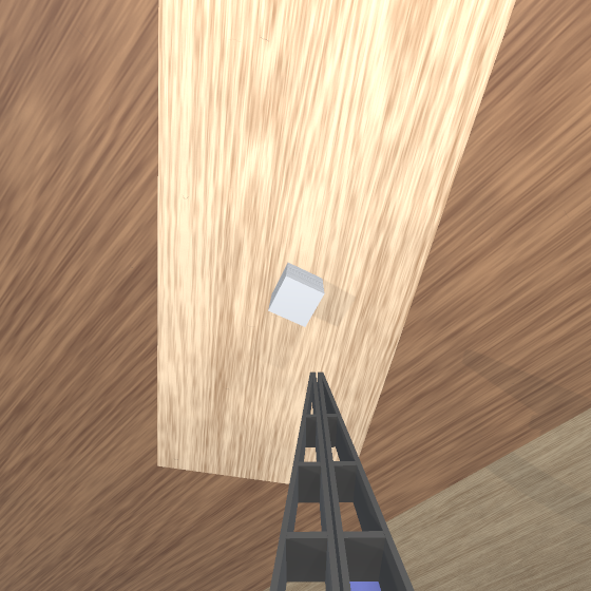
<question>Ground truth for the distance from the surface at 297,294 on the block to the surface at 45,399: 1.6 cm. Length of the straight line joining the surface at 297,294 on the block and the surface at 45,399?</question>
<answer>That 1.6 cm doesn't fit this picture. I'd estimate 30 cm.</answer>
